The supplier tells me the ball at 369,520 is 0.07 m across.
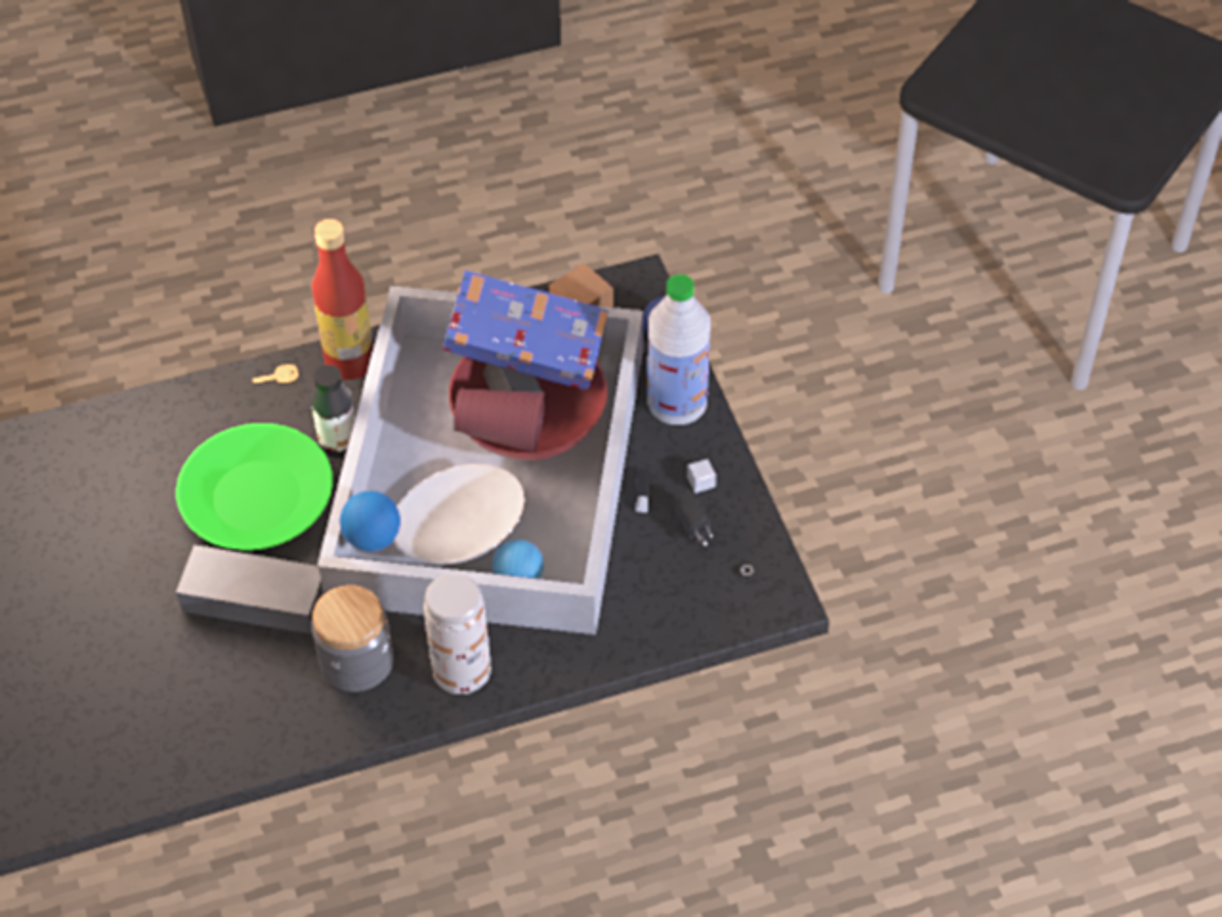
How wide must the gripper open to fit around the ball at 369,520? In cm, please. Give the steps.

Actual span ≈ 7.0 cm, as given
No estimate is needed, so the answer is 7.0 cm.
